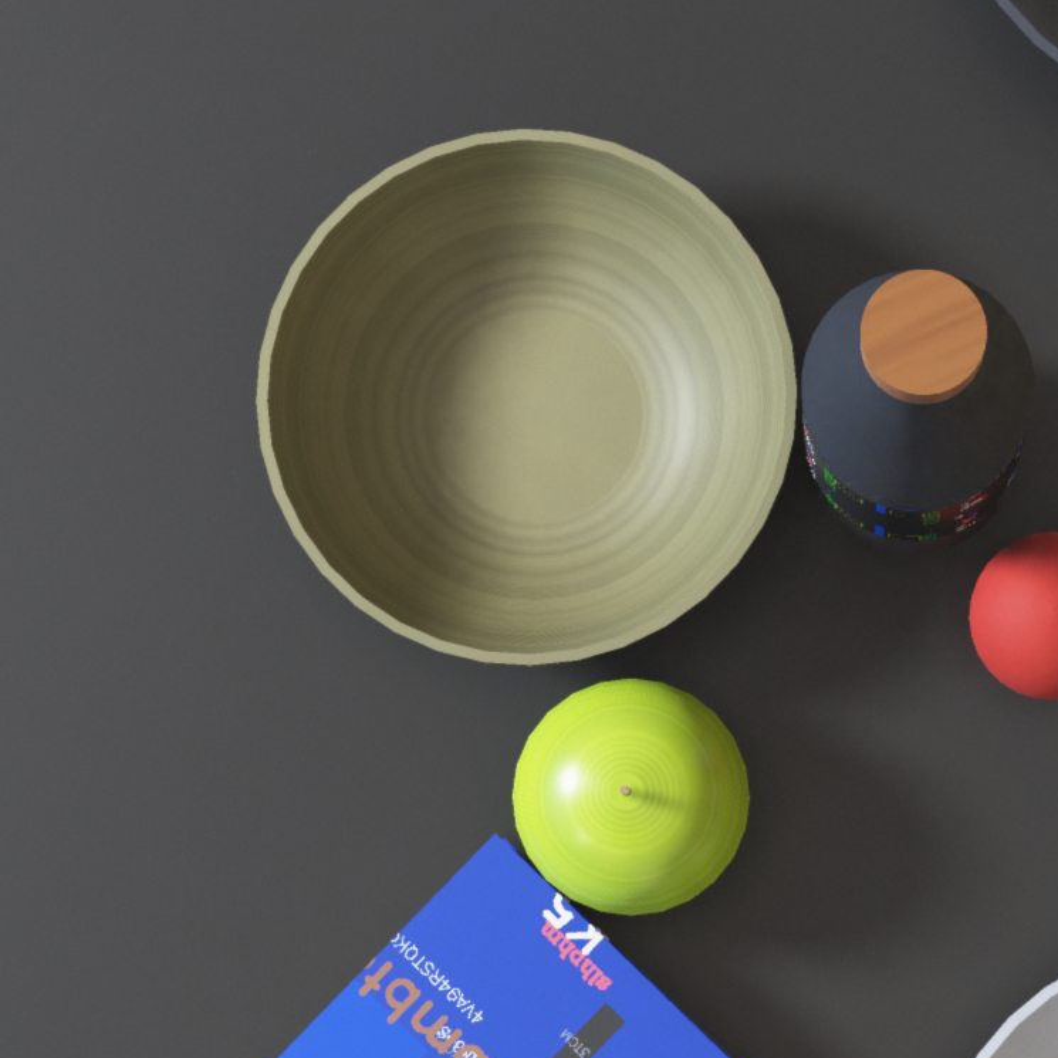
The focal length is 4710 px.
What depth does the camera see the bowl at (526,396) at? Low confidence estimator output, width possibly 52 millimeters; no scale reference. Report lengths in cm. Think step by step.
Real size ≈ 14.8 cm
Endpoints: (334, 213), (719, 581)
Size in the image = √((719 − 334)² + (581 − 213)²) = 533 px
Depth = focal length × real size ÷ size in the image = 4710 × 14.8 ÷ 533 = 130.8 cm
